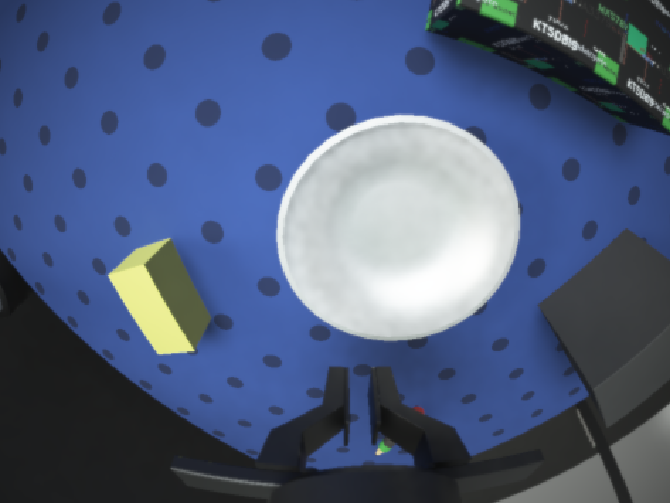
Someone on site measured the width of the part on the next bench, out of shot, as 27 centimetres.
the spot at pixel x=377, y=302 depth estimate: 19 centimetres
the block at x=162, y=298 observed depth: 17 centimetres
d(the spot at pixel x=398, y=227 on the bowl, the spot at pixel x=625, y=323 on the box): 16 centimetres
